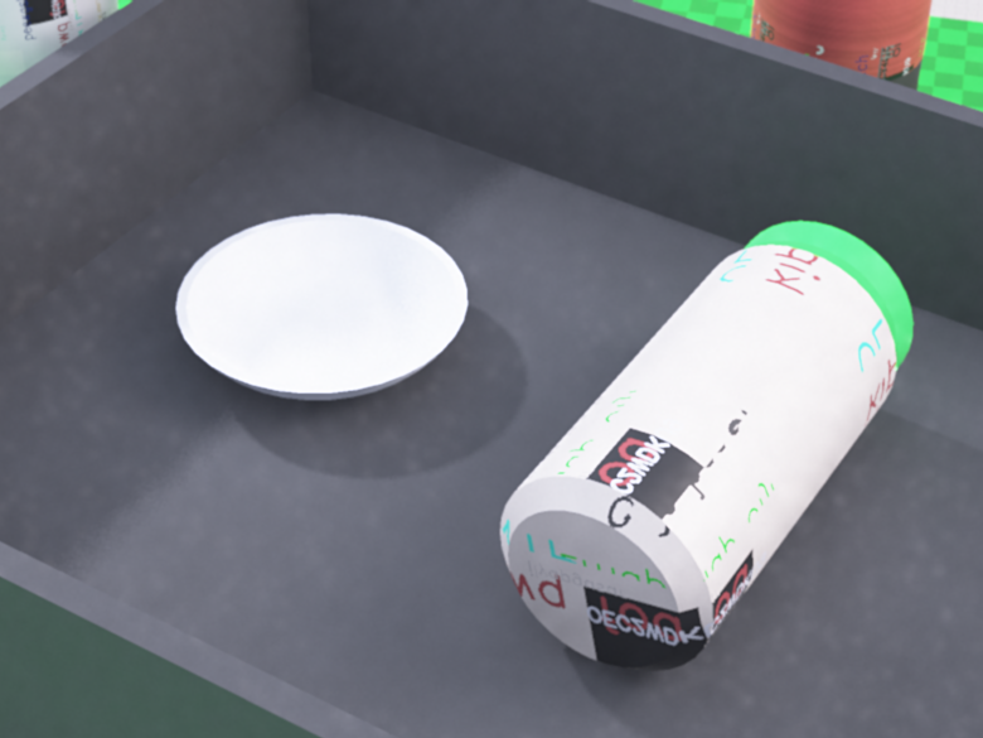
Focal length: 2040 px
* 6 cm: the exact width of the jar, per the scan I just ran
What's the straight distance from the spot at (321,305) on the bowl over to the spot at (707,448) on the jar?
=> I get 17.5 cm.
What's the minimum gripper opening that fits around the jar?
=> 6 cm, as you mentioned.
